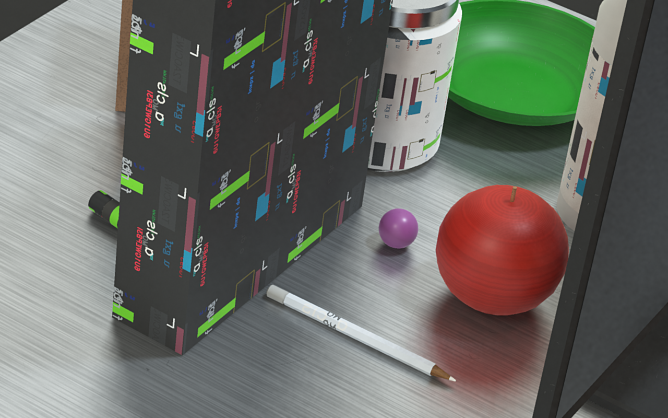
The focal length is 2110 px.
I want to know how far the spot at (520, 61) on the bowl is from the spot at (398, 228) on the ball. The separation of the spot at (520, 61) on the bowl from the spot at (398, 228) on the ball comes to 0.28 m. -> 0.28 m
